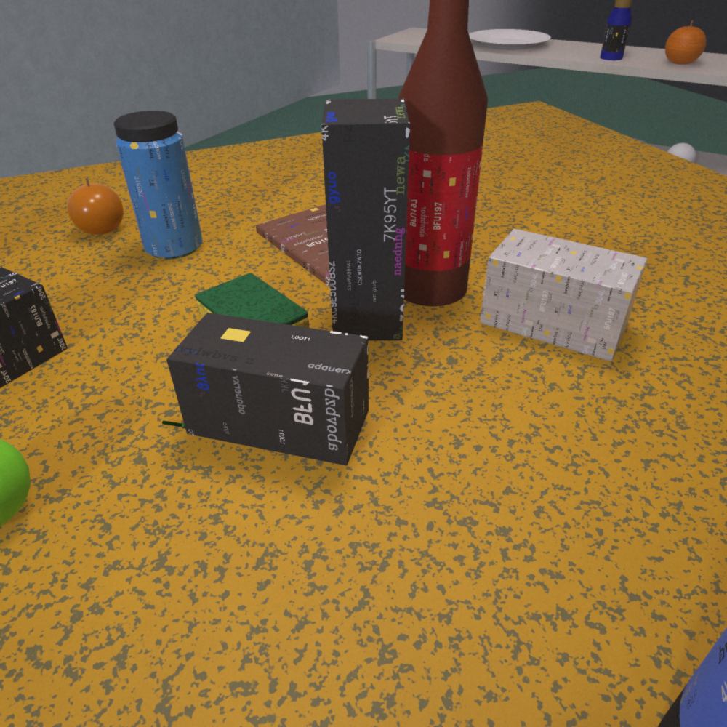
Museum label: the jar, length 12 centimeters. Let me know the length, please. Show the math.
True size ≈ 12.0 cm, as given
There's nothing to calculate: the length is 12.0 cm.
